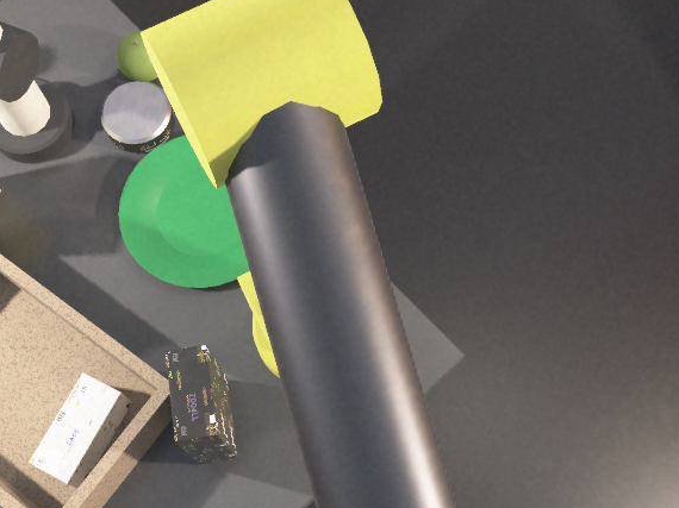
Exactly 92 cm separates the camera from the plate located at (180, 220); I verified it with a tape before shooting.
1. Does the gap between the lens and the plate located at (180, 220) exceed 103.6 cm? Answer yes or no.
no
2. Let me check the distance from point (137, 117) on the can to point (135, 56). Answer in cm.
5.6
